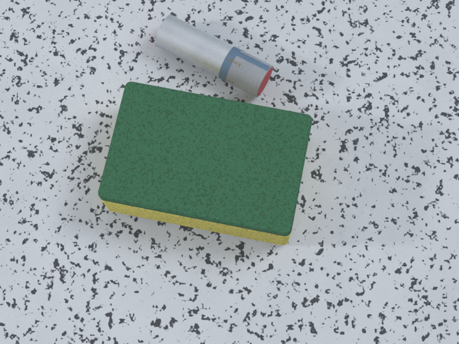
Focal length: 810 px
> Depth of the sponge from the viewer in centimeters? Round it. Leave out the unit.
44
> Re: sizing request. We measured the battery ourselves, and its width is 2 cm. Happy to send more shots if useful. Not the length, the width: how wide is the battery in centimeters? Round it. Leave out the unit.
2
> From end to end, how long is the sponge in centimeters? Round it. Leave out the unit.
10
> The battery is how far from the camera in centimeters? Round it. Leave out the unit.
46
